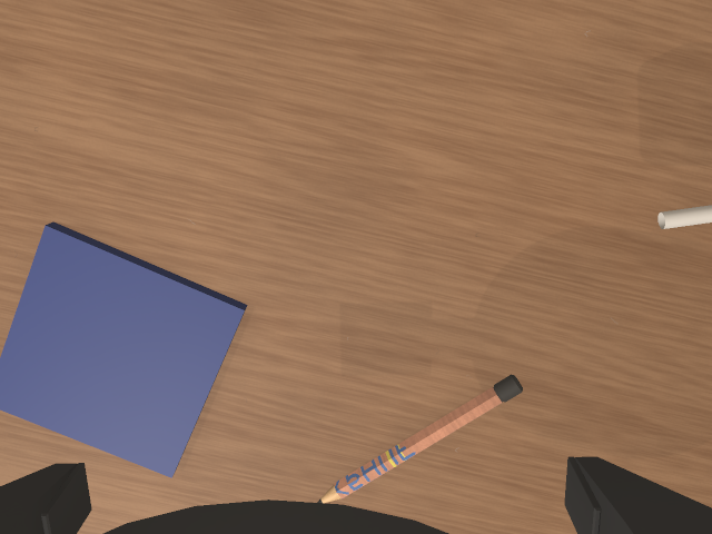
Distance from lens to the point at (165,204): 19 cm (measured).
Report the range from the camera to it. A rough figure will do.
19 cm
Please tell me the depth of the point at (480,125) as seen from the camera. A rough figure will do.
approximately 18 cm
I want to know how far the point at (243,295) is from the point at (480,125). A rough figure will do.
approximately 8 cm
